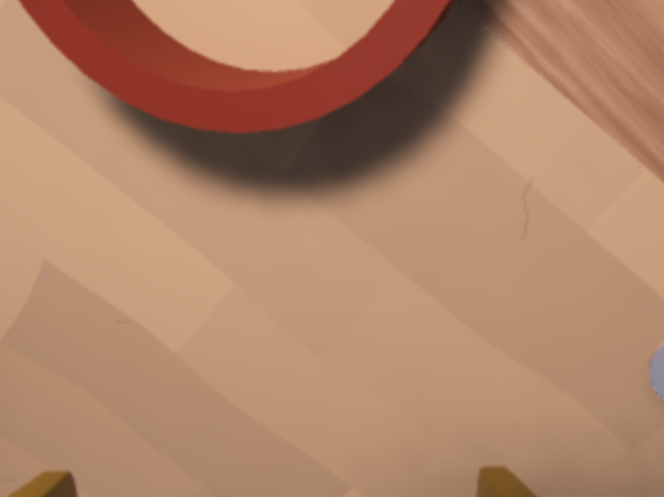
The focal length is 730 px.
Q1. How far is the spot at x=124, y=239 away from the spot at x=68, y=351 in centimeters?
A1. 4.1 cm

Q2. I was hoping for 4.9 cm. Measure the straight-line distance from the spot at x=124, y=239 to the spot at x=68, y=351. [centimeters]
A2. 4.1 cm

